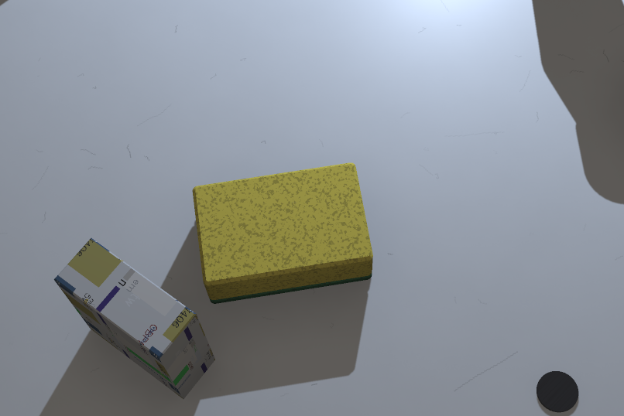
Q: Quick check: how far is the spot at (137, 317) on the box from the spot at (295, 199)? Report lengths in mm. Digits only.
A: 132
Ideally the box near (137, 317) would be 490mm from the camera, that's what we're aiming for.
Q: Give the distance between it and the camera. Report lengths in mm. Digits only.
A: 539
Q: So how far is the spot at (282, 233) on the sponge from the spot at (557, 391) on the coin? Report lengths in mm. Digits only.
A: 187
